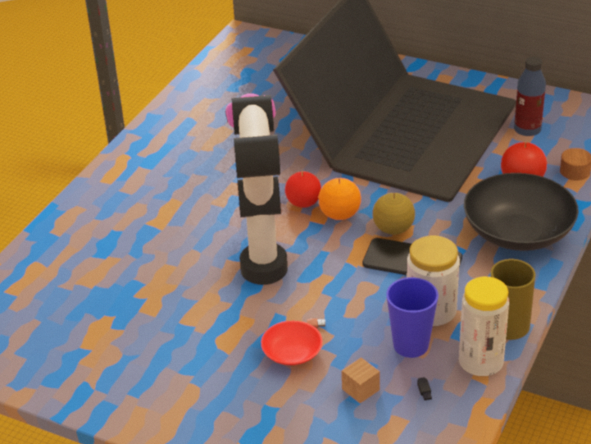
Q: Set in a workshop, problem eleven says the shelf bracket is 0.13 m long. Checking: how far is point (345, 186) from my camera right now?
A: 2.18 m
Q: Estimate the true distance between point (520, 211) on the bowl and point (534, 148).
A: 0.12 m
